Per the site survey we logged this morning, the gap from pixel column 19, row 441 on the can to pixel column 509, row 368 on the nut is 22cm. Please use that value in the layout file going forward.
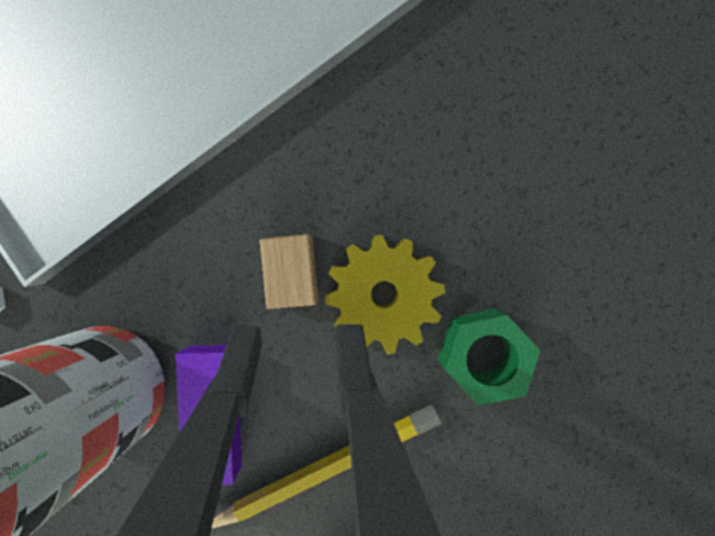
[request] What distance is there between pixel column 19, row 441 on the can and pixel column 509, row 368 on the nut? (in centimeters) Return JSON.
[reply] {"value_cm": 22}
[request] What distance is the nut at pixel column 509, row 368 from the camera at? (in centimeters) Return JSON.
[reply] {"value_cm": 23.7}
